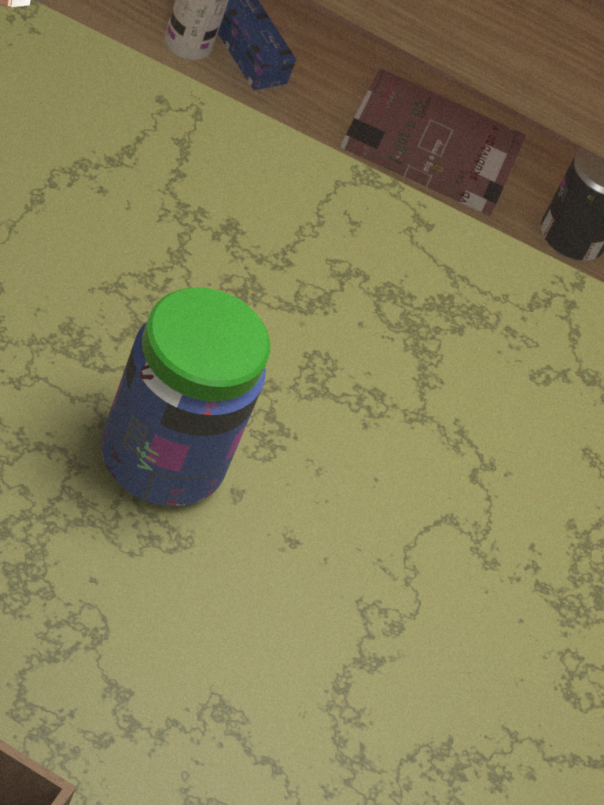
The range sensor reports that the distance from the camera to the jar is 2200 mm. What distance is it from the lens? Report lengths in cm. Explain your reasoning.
Depth = 220.0 cm (as stated)
There's nothing to calculate: the depth is 220.0 cm.
